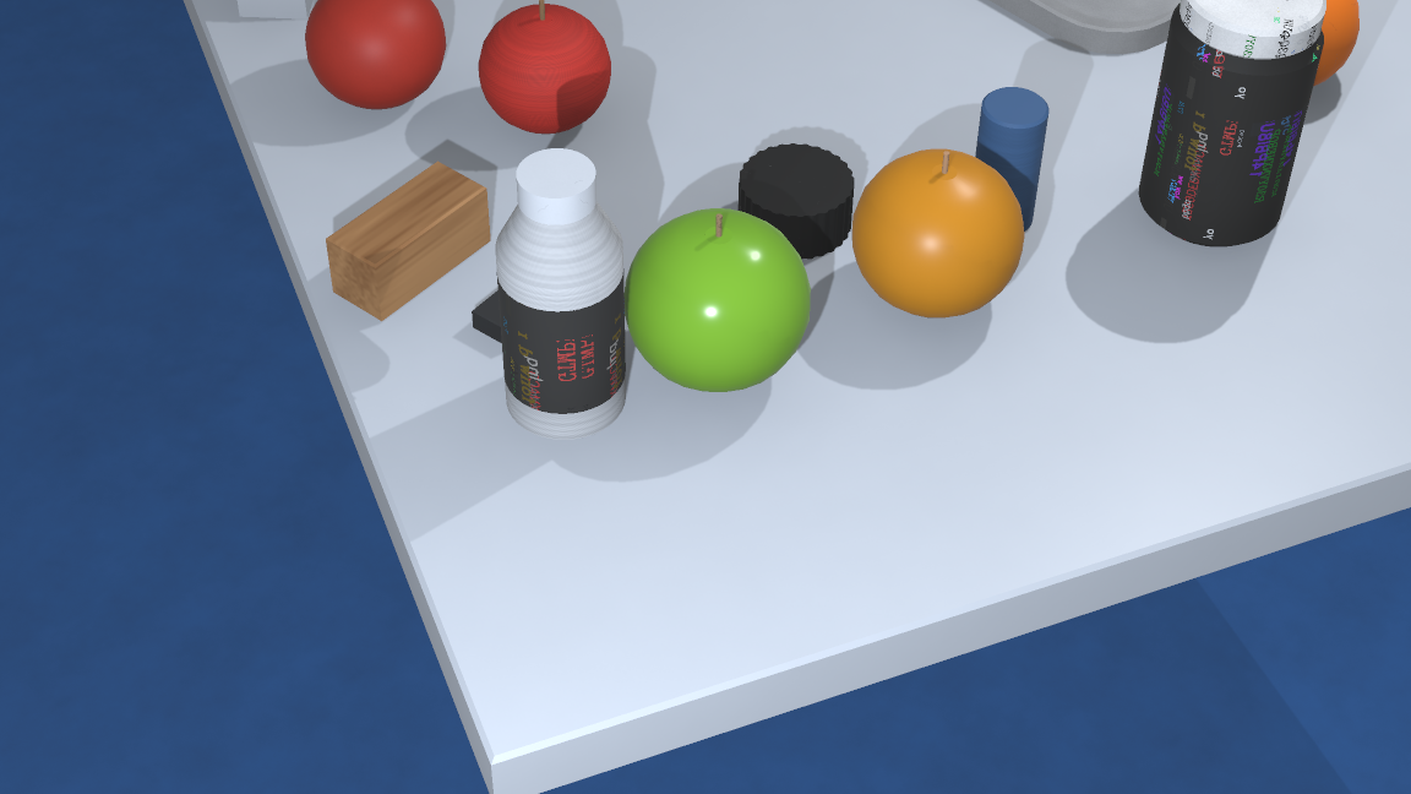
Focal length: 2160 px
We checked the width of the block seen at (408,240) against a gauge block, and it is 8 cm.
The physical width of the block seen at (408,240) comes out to 8 cm.
